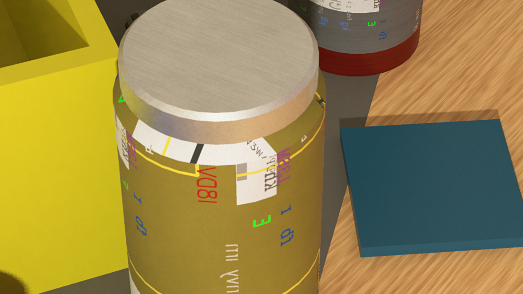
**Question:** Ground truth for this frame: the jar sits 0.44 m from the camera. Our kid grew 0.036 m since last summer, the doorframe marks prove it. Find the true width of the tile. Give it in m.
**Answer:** Around 0.064 m

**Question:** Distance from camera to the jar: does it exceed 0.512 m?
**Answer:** No

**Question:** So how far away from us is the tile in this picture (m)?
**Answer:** Around 0.576 m

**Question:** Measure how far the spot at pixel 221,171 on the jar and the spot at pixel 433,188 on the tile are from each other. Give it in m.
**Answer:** Around 0.154 m

